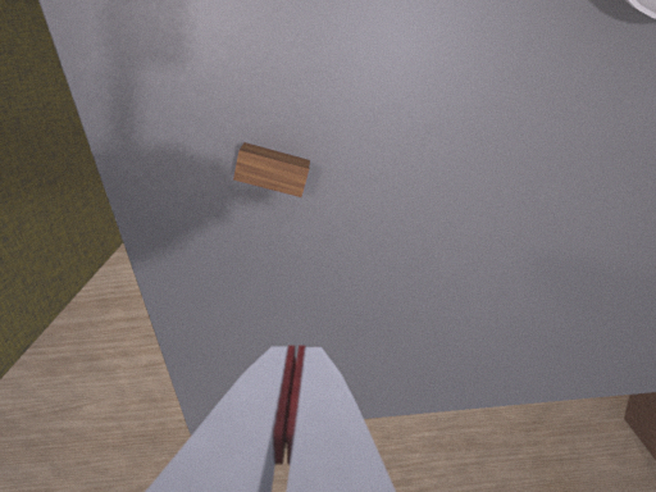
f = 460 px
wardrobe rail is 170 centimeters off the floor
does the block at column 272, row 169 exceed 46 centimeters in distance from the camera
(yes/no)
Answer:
no
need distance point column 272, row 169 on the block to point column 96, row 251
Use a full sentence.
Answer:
The direct distance between point column 272, row 169 on the block and point column 96, row 251 works out to 81.6 centimeters.
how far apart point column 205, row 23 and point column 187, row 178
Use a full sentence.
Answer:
A straight line from point column 205, row 23 to point column 187, row 178 would be 13.1 centimeters long.
